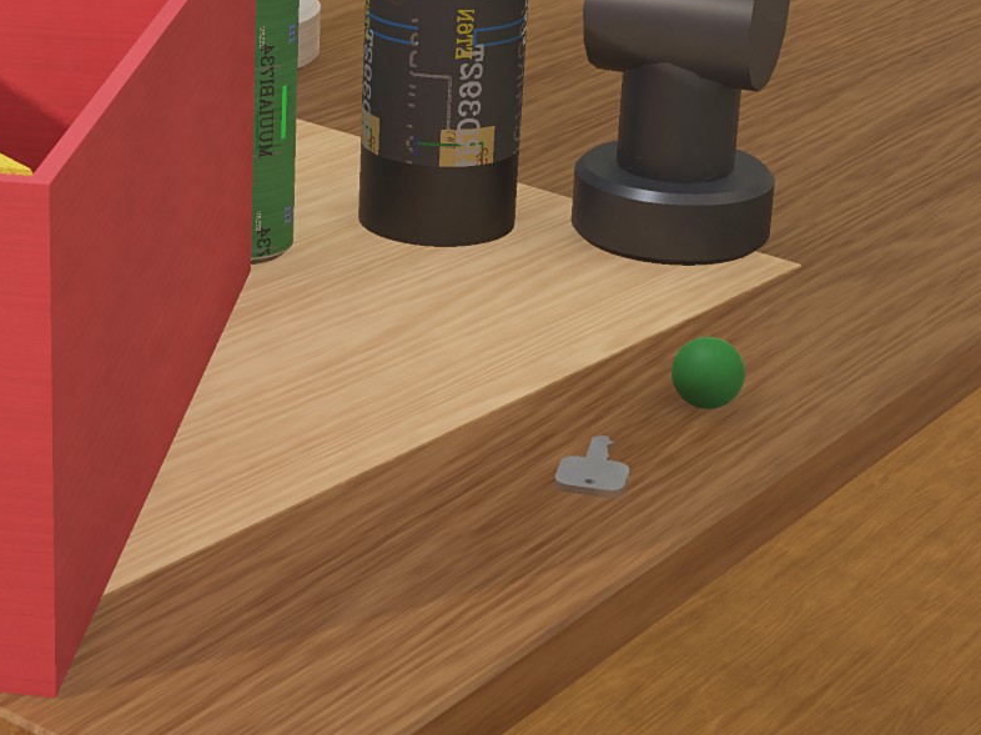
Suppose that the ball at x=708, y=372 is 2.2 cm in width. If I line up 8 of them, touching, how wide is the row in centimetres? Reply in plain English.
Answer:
That would be 17.6 cm.
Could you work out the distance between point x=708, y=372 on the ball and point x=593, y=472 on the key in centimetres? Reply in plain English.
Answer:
6.2 cm
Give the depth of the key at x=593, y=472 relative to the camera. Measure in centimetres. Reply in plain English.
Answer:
The depth is 70.4 cm.
